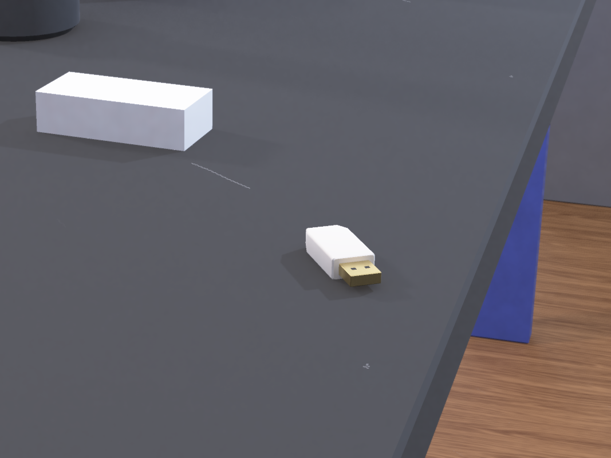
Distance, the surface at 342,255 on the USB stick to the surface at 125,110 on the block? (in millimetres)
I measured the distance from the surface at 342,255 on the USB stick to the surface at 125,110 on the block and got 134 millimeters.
134 millimeters
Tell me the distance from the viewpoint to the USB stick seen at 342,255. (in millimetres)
436 millimeters
